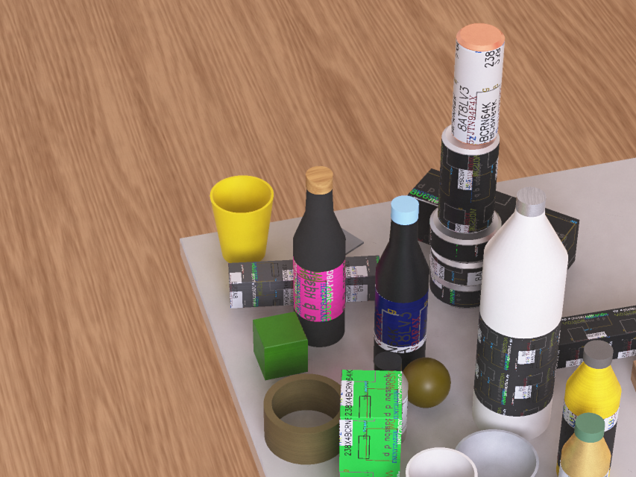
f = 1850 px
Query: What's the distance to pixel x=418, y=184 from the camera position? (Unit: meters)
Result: 2.29
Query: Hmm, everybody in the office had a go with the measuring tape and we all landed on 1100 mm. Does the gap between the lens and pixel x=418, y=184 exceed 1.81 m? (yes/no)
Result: No.
